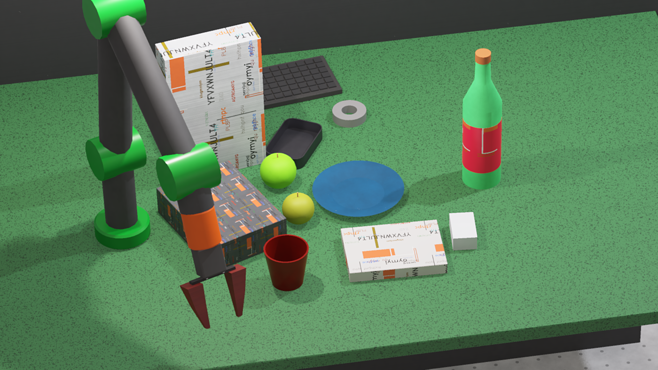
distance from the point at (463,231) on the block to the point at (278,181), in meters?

Around 0.39 metres.

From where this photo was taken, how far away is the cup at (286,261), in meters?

Somewhere near 5.19 metres.

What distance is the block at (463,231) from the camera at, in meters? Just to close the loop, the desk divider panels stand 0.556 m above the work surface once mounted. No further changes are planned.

The depth is 5.24 metres.

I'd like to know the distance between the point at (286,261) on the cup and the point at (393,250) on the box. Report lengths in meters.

0.2 metres

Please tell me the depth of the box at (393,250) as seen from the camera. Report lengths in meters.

Approximately 5.21 metres.

